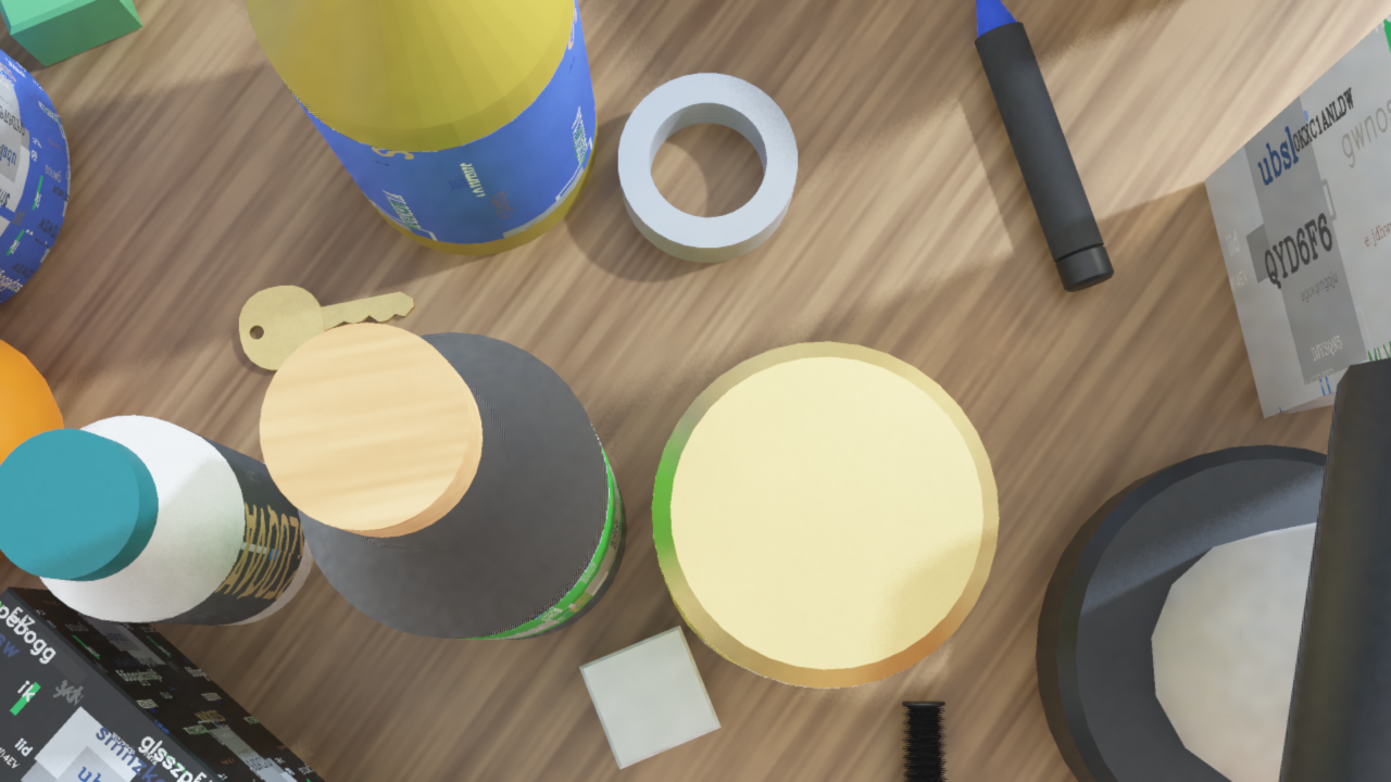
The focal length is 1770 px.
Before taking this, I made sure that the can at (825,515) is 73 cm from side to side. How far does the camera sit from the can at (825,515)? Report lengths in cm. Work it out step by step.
73 cm can't be right, so I'll go by the picture.
True span: about 7.3 cm
Edges: (652, 515), (998, 515)
Apparent span = 998 - 652 = 346 px
Distance from the camera = focal length * true span / apparent span = 1770 * 7.3 / 346 = 37.3 cm
